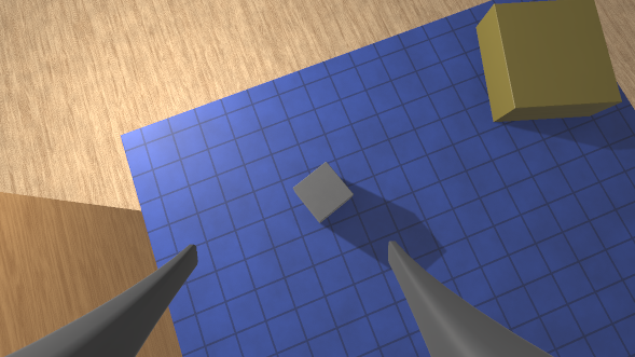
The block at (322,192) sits 41 cm from the camera.
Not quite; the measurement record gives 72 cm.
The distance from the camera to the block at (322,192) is 72 cm.
